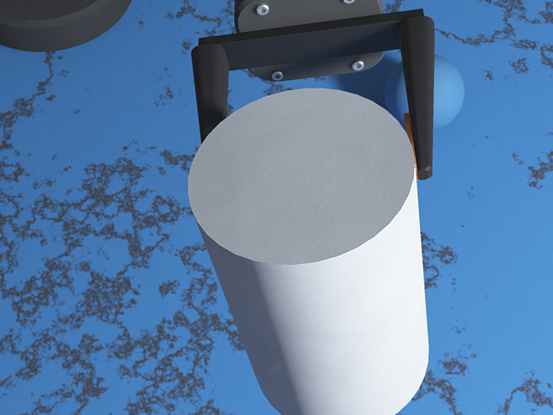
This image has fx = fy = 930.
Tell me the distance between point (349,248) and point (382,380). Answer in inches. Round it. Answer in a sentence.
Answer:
The distance from point (349,248) to point (382,380) is 3 inches.
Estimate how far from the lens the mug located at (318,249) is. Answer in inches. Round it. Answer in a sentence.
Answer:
Seen from the camera, the mug located at (318,249) lies at a depth of 10 inches.
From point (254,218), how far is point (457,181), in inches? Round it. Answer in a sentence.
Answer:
Measured point to point, point (254,218) and point (457,181) are 17 inches apart.
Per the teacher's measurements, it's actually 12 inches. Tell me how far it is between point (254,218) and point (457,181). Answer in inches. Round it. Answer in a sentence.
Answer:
Going straight from point (254,218) to point (457,181) covers 12 inches.
